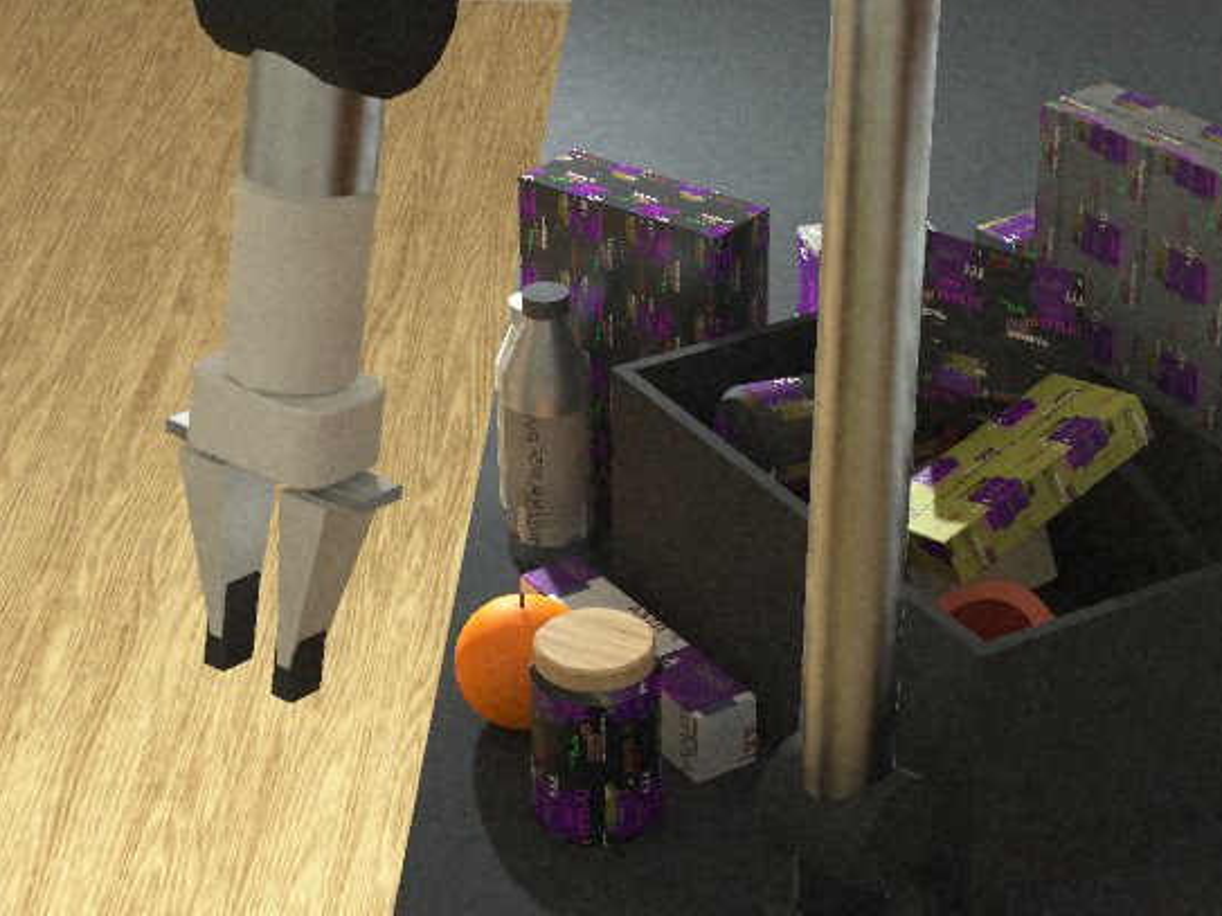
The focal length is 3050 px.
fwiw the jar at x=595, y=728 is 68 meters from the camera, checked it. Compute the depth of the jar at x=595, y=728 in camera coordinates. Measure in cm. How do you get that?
68 meters can't be right, so I'll go by the picture.
Actual size ≈ 7.1 cm
Edge pixels: (532, 728), (660, 728)
Size in pixels = 660 - 532 = 128 px
Depth = focal length · actual size / size in pixels = 3050 · 7.1 / 128 = 169.2 cm
